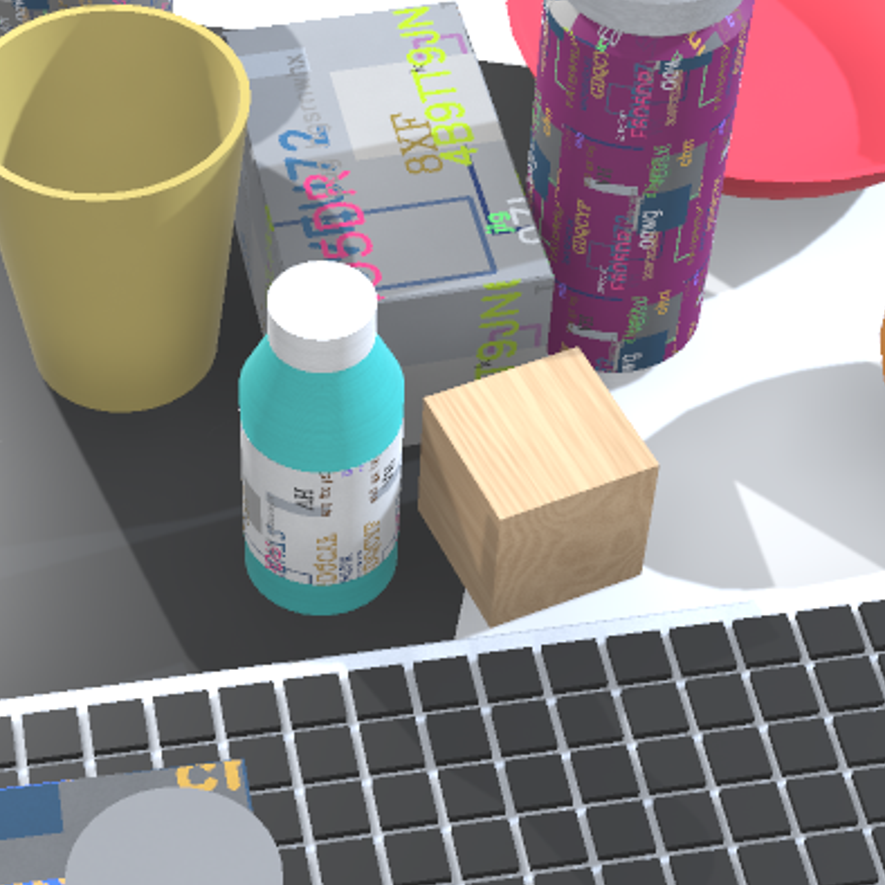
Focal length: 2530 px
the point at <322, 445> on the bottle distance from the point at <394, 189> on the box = 115 millimetres
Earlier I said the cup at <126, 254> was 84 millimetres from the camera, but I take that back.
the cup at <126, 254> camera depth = 747 millimetres
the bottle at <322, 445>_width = 45 millimetres
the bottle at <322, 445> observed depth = 703 millimetres
